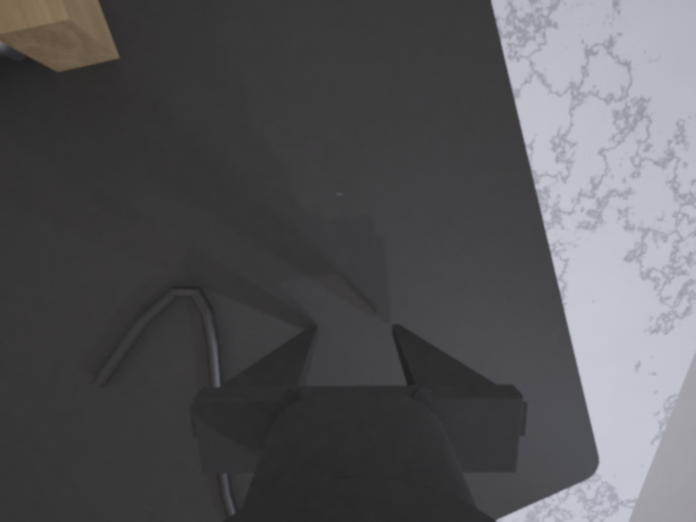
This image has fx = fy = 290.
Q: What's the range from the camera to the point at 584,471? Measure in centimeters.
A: 18.3 centimetres.
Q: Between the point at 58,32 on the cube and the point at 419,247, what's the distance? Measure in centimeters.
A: 15.7 centimetres.
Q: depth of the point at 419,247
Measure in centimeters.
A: 14.5 centimetres.
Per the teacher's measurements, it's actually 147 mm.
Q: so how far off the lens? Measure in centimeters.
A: 14.7 centimetres.
